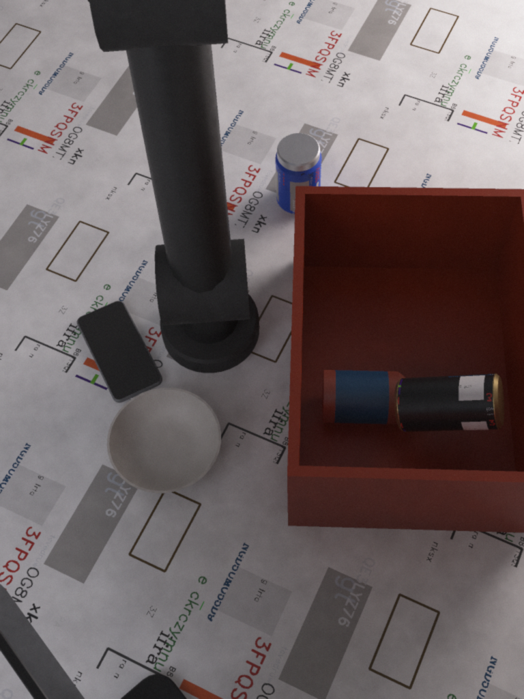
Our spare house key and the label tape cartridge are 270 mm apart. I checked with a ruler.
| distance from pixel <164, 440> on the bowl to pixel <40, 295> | 299 mm |
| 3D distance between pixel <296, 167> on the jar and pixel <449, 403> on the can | 416 mm |
